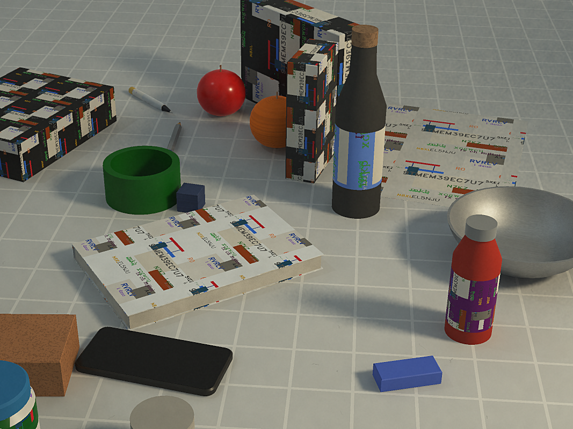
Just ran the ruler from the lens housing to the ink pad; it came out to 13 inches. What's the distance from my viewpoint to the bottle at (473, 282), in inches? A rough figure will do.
37
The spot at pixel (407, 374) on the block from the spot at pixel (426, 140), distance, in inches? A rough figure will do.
22
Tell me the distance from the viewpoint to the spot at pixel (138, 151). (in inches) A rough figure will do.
49
